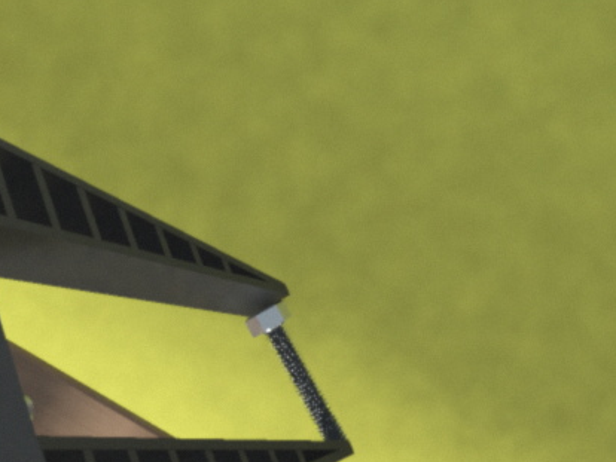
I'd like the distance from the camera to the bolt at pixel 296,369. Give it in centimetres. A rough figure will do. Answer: around 29 centimeters
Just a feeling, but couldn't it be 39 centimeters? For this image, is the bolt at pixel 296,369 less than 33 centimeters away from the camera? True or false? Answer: true
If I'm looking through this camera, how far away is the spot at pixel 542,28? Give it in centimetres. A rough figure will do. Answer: around 155 centimeters
